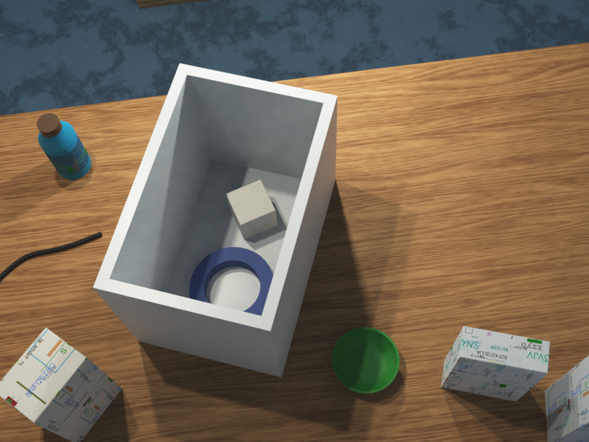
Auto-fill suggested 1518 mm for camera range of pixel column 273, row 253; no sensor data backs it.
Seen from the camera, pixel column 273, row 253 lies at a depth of 1090 mm.
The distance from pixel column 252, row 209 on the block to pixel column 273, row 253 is 73 mm.
